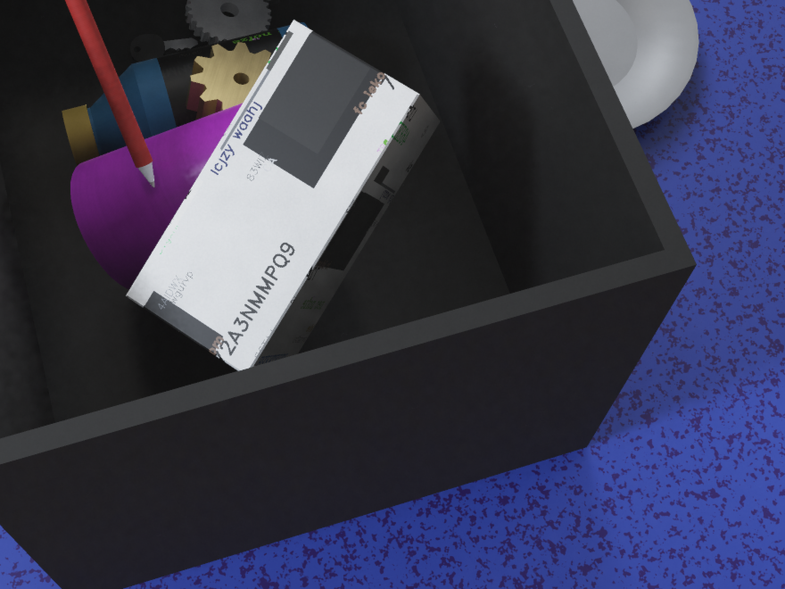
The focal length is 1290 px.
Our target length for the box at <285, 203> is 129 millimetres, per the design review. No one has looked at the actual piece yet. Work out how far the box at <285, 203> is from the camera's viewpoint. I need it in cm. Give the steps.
Physical size ≈ 12.8 cm
Opposite edges: (199, 345), (370, 65)
Size in the image = sqrt((370 - 199)^2 + (345 - 65)^2) = 328 px
Distance from the camera = focal length * physical size / size in the image = 1290 * 12.8 / 328 = 50.3 cm
